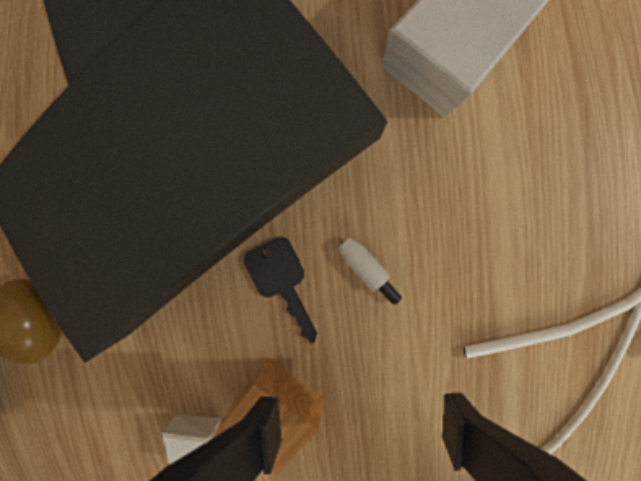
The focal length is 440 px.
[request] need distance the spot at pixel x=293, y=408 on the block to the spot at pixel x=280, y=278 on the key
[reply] 56mm.
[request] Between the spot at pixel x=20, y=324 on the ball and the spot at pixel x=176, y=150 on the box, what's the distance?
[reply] 112mm.
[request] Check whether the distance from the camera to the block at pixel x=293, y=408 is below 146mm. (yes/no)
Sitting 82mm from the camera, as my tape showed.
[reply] Yes.
